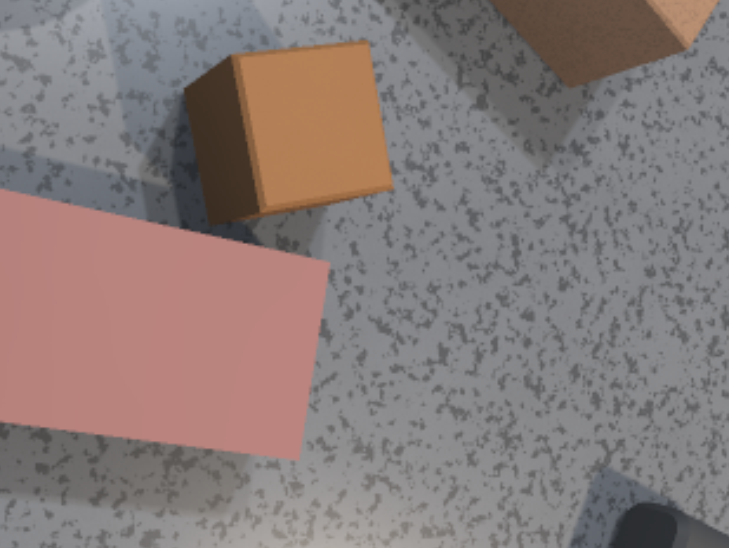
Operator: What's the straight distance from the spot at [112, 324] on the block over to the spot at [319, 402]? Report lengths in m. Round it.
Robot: 0.07 metres
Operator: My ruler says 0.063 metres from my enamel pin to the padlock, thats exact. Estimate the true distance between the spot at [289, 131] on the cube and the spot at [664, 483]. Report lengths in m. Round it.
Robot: 0.17 metres
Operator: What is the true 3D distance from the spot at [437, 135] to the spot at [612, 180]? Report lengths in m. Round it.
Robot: 0.06 metres
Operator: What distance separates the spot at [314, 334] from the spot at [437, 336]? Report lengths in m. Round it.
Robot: 0.05 metres
